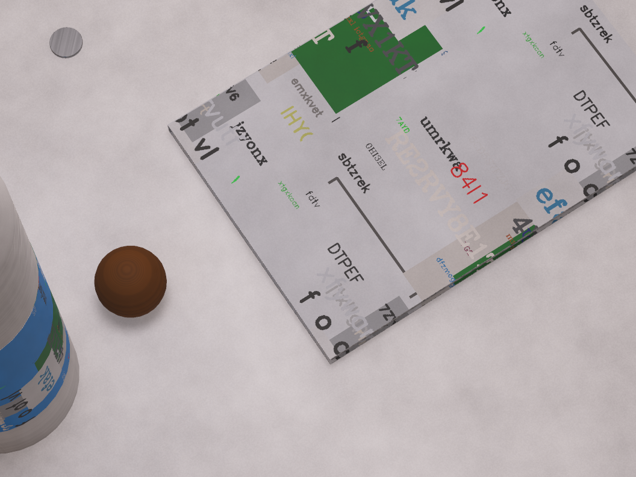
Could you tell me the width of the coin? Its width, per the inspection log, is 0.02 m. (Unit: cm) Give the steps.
Real size = 2.0 cm (given)
There's nothing to calculate: the width is 2.0 cm.
